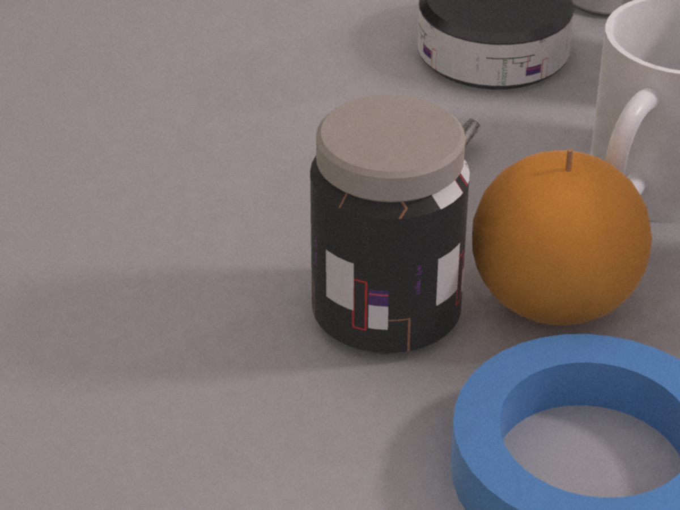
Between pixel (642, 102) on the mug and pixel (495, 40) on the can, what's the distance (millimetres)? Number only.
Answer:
143
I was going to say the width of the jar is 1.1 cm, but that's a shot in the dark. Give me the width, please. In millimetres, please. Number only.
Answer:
65
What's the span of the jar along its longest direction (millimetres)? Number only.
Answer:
111
